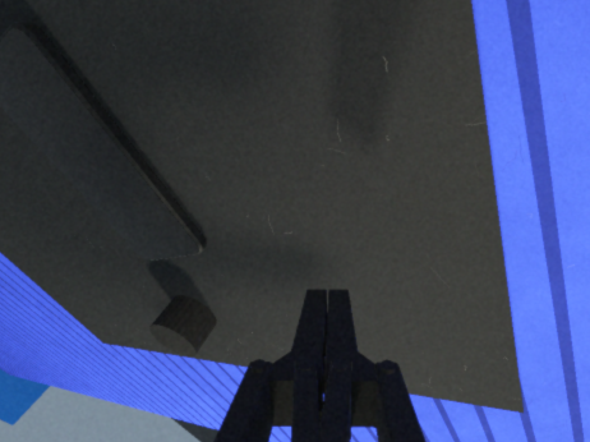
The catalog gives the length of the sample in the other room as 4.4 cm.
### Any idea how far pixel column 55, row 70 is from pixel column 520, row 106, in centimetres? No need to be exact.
22 cm

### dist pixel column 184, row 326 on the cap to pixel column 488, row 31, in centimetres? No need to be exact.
29 cm

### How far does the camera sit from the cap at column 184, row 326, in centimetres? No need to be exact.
29 cm

